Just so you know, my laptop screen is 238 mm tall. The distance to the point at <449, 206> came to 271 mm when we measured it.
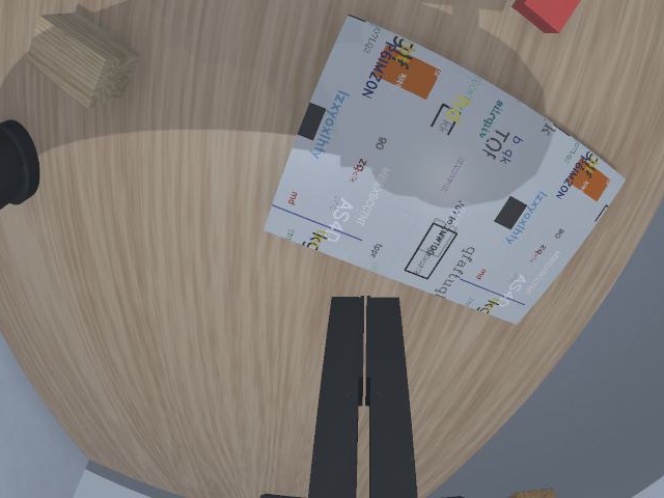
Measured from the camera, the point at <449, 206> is 271 mm away.
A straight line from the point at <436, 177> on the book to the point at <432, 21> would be 122 mm long.
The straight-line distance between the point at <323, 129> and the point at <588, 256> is 298 mm.
